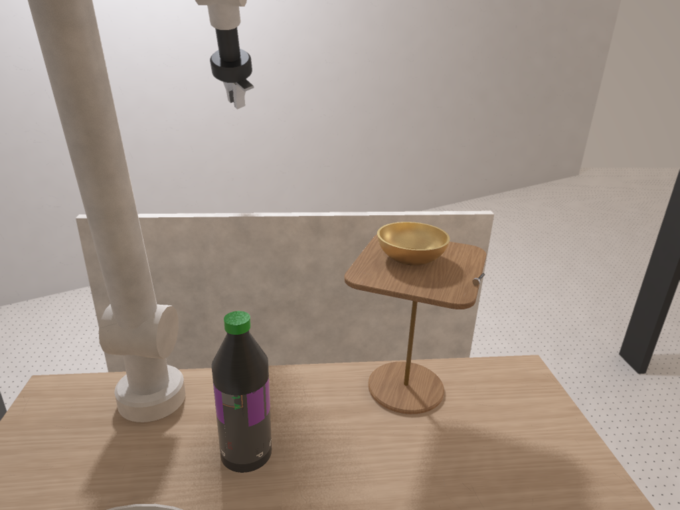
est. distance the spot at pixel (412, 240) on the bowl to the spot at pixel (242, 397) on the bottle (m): 0.328
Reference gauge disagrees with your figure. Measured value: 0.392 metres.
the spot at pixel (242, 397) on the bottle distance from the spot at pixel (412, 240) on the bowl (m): 0.392
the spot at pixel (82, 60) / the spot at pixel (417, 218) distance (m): 0.866
